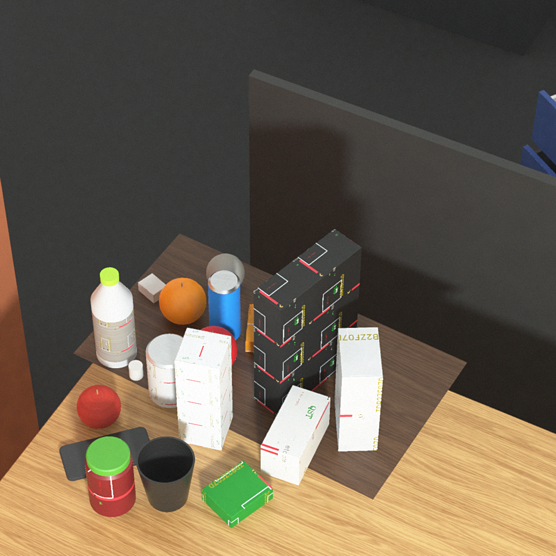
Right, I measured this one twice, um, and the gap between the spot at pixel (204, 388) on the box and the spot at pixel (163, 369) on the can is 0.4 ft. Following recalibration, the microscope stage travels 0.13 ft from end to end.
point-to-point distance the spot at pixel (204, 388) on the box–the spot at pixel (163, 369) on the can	0.4 ft.
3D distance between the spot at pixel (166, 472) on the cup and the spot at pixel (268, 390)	0.7 ft.
